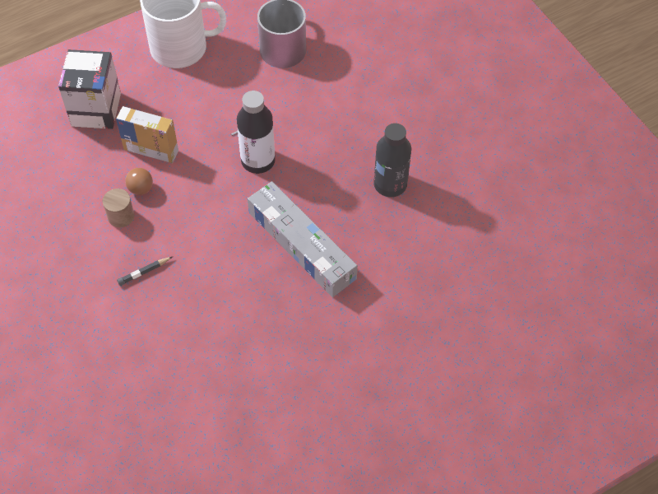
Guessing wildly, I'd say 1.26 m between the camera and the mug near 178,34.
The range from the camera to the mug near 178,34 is 1.68 m.
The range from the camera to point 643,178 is 1.64 m.
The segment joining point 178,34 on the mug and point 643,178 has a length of 0.73 m.
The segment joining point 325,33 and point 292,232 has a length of 0.41 m.
